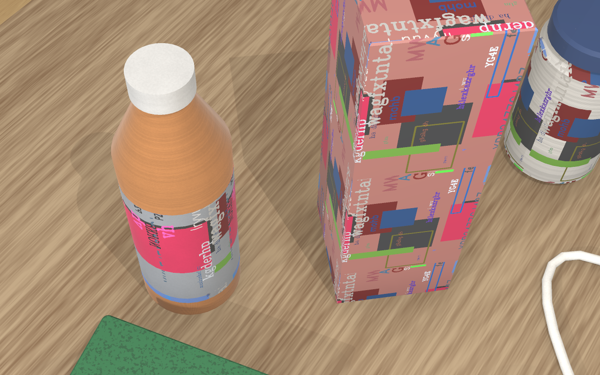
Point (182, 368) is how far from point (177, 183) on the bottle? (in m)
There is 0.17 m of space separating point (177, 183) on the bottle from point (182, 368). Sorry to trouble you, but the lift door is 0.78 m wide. 0.17 m
